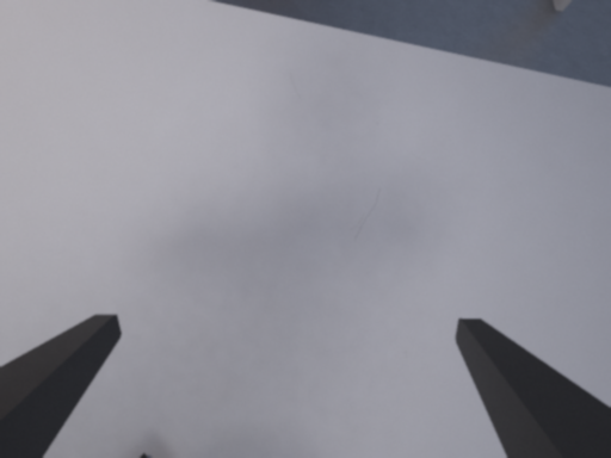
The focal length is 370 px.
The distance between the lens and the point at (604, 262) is 275 millimetres.
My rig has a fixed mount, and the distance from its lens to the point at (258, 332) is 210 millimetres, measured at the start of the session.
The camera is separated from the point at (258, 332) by 210 millimetres.
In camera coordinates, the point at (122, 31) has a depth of 268 millimetres.
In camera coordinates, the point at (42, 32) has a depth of 255 millimetres.
